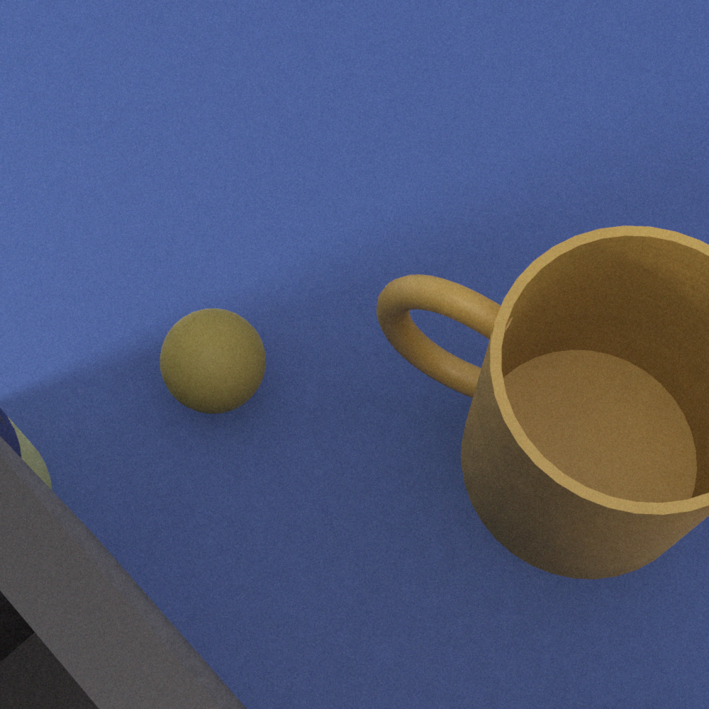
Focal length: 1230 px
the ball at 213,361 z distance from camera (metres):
0.383
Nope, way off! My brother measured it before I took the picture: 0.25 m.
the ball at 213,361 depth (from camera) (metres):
0.25
